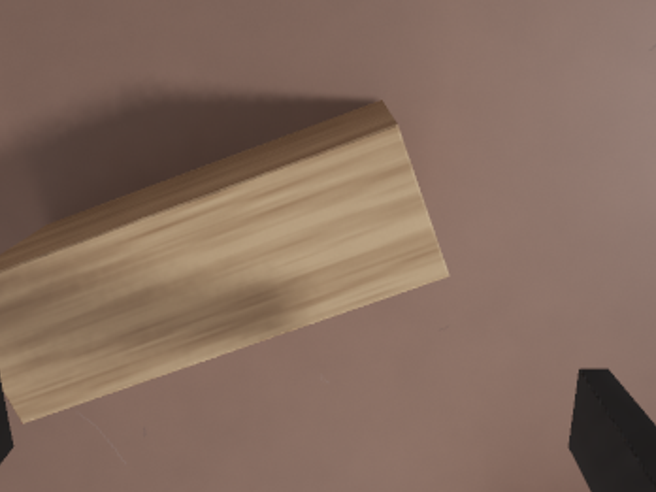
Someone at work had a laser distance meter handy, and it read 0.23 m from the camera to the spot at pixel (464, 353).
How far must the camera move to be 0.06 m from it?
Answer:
0.17 m
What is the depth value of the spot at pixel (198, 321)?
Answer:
About 0.163 m
